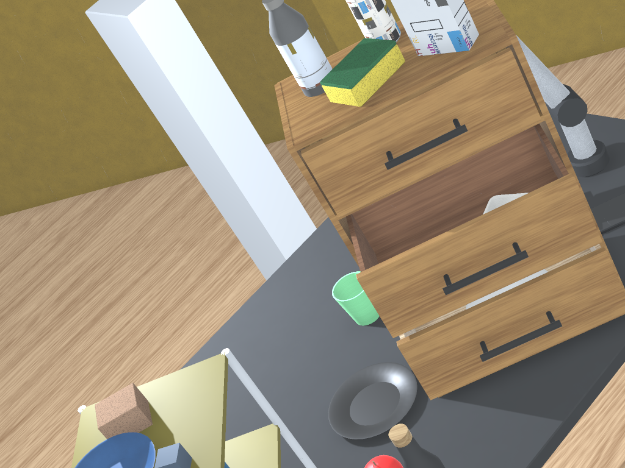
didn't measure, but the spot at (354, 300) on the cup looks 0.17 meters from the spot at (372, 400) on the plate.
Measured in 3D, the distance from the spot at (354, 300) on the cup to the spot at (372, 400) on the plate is 0.21 meters.
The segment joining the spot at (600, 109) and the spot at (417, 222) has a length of 2.35 meters.
